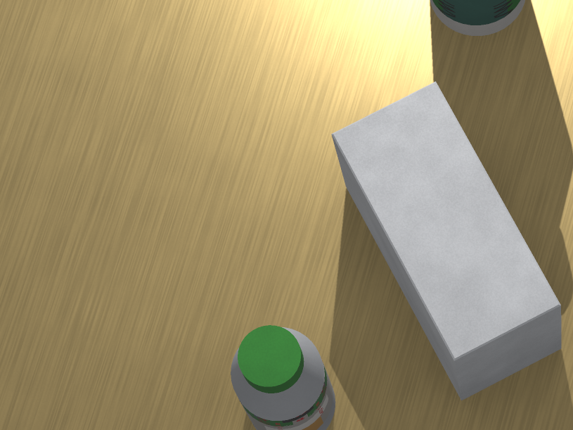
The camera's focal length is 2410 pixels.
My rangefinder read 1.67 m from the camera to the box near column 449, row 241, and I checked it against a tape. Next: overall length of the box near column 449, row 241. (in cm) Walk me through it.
Depth = 167.0 cm (given)
Edge pixels: (380, 110), (520, 369)
Size in the image = √((520 - 380)² + (369 - 110)²) = 294 px
True size = depth · size in the image / focal length = 167.0 · 294 / 2410 = 20.4 cm
